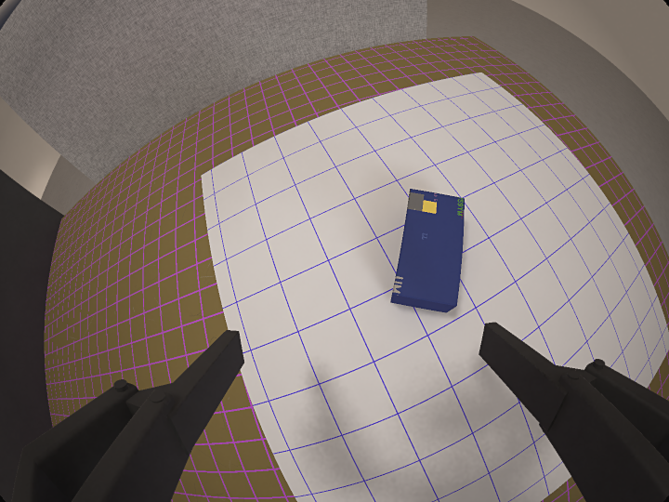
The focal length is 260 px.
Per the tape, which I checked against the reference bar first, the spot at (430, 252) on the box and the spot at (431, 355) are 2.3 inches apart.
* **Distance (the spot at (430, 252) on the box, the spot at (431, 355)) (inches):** 2.3
